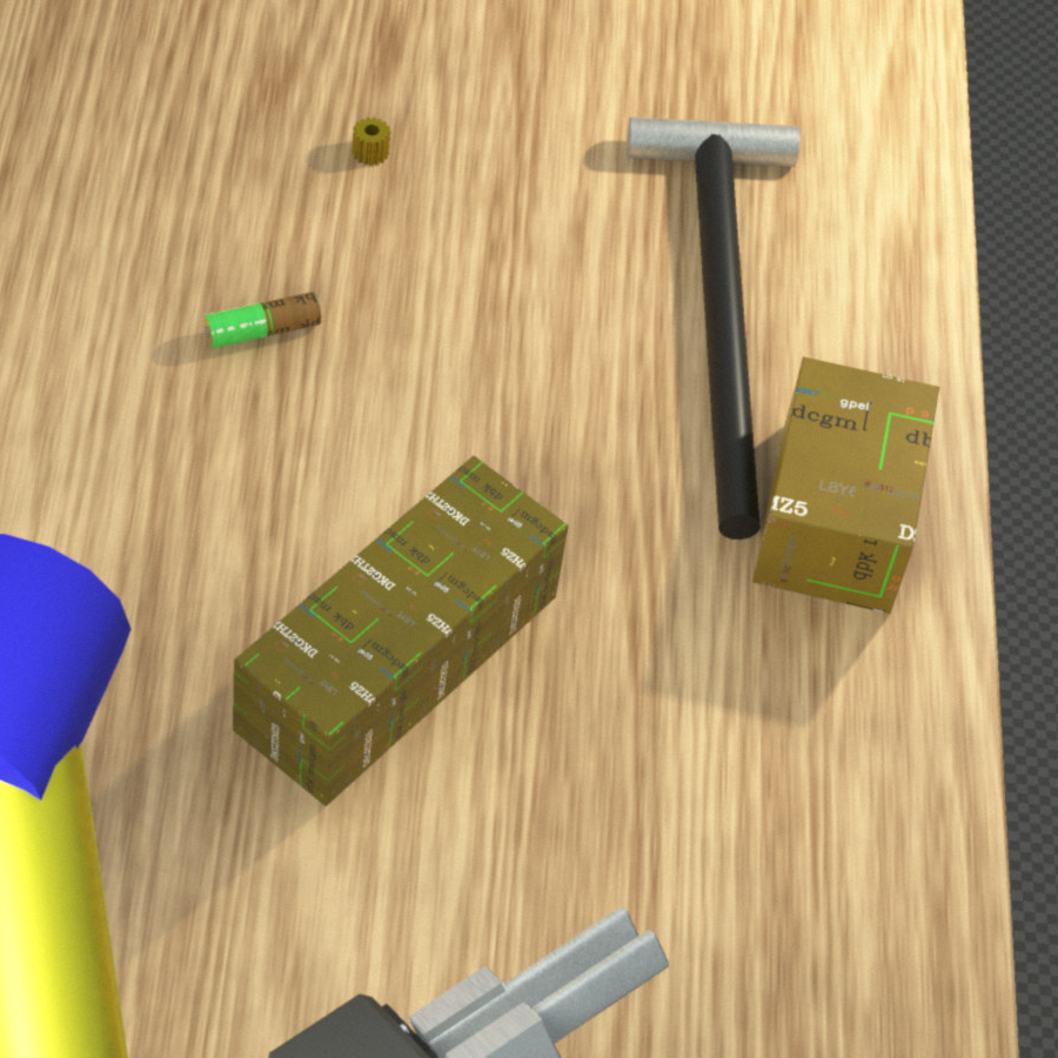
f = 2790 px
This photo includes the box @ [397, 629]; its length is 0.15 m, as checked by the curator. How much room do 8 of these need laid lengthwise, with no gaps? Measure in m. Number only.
1.2
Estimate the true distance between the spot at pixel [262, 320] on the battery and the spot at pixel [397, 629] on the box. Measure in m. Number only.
0.2
